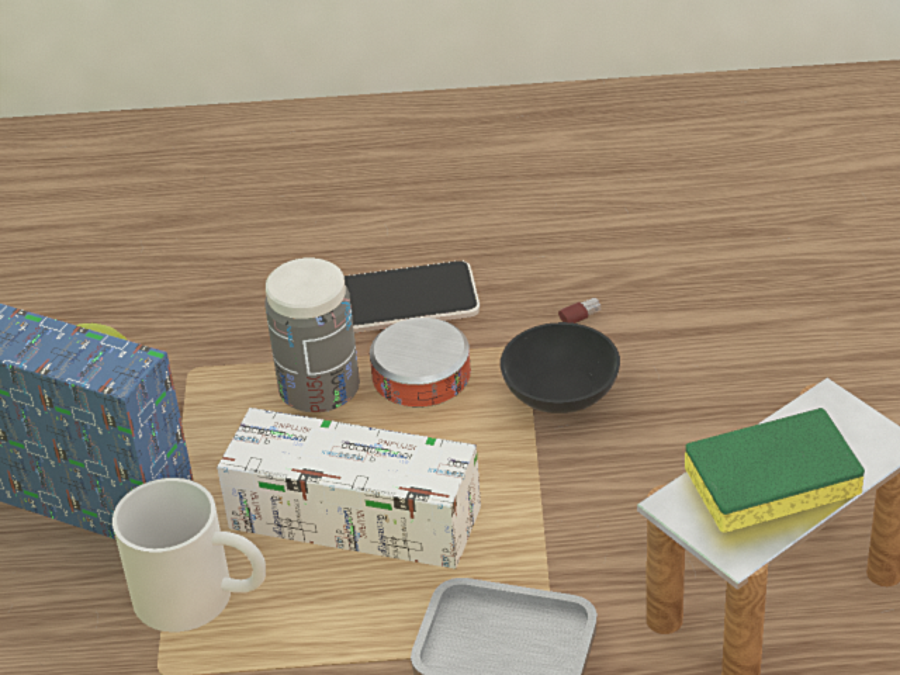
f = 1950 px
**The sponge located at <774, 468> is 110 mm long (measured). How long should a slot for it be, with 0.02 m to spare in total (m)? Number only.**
0.13

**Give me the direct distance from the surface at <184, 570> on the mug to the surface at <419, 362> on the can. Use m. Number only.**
0.29

